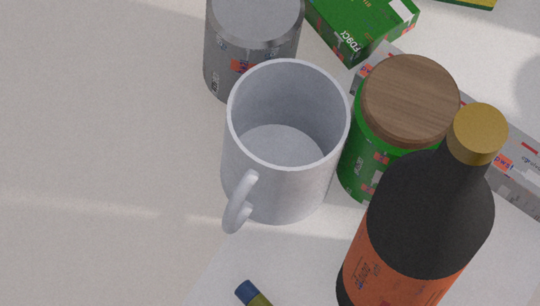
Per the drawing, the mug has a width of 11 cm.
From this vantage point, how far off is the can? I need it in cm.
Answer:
roughly 105.7 centimeters
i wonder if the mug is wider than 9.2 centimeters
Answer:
yes
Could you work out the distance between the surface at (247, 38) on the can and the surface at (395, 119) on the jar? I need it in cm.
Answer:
roughly 15.9 centimeters
